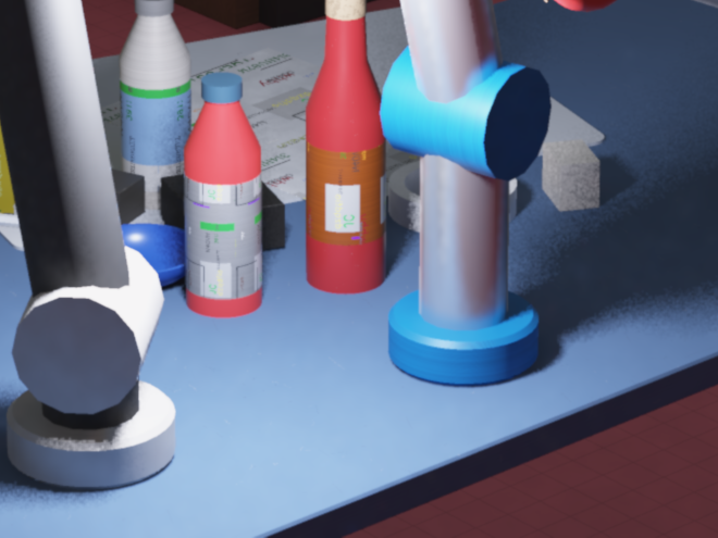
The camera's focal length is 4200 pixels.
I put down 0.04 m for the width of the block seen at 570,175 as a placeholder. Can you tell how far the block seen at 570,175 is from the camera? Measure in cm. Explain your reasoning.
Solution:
Actual size ≈ 4.6 cm
Edges: (543, 174), (599, 176)
Size in pixels = √((599 − 543)² + (176 − 174)²) = 56 px
Depth = focal length × actual size / size in pixels = 4200 × 4.6 / 56 = 345.0 cm
